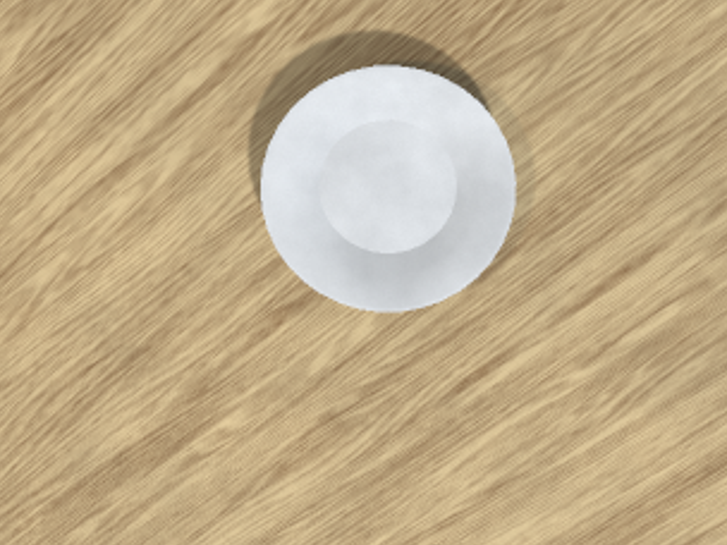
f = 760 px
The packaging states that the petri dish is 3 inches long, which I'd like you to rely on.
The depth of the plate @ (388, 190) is 17 inches.
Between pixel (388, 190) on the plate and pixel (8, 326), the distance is 10 inches.
